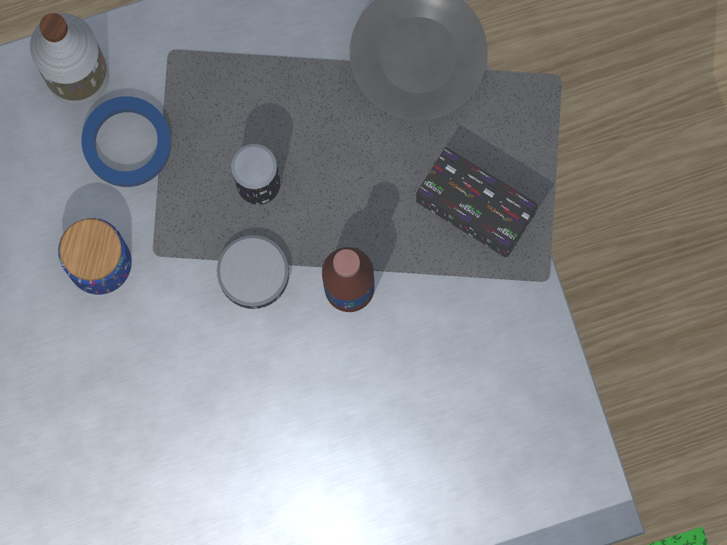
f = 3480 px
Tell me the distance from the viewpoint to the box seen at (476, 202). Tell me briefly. Estimated at 4.09 m.
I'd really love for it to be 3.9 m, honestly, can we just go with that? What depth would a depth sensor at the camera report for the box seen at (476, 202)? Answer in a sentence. I'd say 4.09 m.
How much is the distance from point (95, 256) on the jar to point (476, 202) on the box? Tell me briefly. Approximately 0.45 m.
